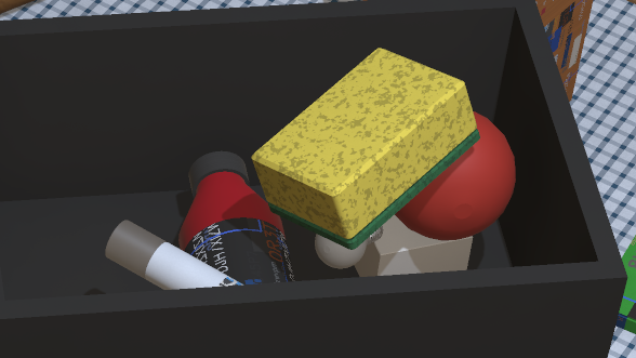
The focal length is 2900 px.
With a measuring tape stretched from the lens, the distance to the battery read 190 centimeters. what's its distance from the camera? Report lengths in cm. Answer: 190
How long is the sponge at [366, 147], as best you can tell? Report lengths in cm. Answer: 14
